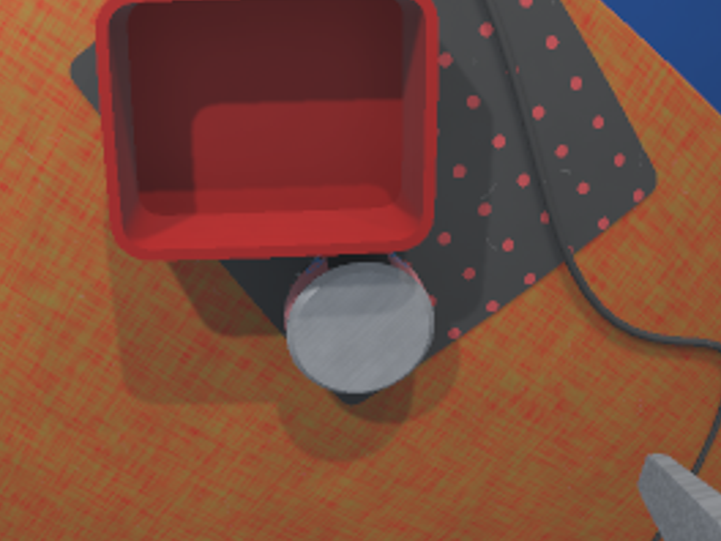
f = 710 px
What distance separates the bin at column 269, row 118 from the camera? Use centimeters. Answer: approximately 37.7 centimetres
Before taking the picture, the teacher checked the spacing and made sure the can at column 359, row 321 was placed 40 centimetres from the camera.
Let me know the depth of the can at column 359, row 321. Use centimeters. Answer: 40 centimetres
